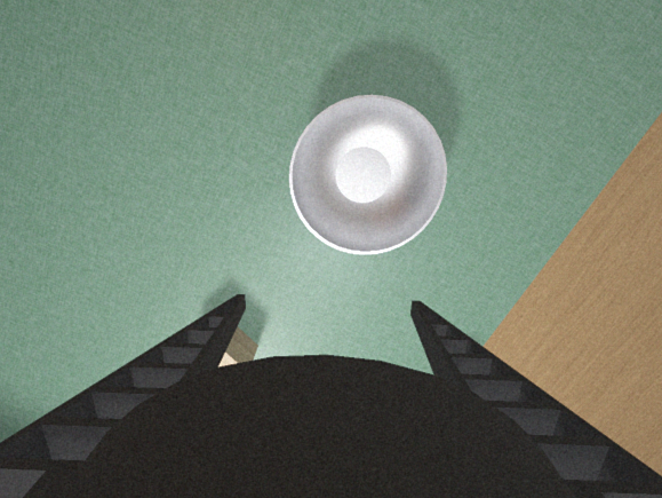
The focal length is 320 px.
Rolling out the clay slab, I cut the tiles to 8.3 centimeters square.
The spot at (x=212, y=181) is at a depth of 41.8 centimeters.
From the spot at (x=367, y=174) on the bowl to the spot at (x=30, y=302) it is 53.8 centimeters.
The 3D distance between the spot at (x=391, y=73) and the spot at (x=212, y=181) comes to 26.3 centimeters.
